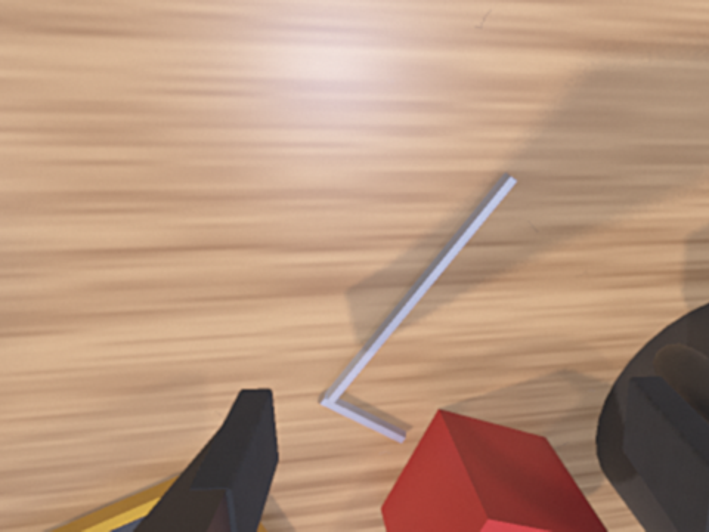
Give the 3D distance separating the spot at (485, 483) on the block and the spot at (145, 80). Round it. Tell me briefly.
They're about 11 centimeters apart.
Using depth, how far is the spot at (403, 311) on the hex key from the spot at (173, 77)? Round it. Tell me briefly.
~7 centimeters
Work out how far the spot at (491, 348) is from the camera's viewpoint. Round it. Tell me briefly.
About 15 centimeters.
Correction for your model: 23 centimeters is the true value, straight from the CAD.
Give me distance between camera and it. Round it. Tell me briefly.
That's given as 23 centimeters.
